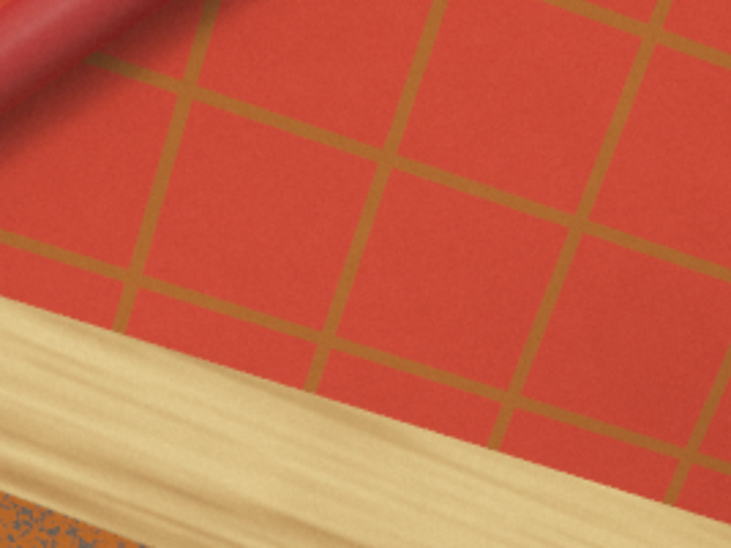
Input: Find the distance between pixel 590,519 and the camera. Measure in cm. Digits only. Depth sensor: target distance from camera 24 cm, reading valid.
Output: 24
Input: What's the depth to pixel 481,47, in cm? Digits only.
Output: 20.9
